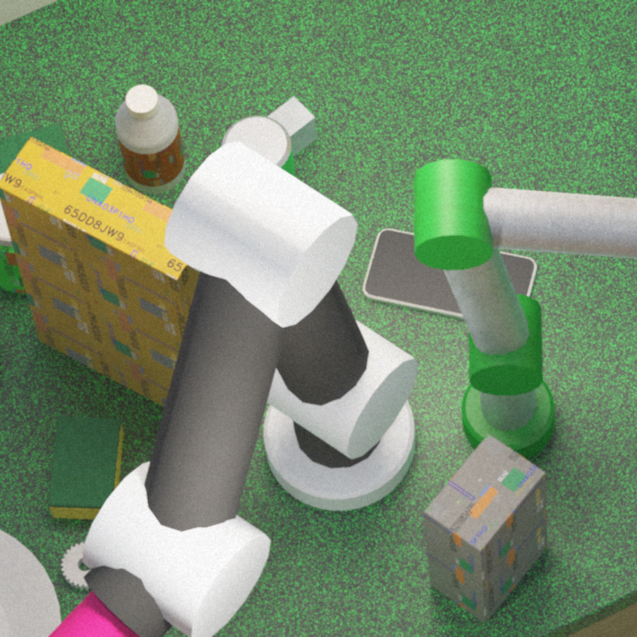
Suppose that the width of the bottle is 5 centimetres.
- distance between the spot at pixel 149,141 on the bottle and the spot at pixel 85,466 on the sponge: 28 centimetres
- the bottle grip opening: 5 centimetres
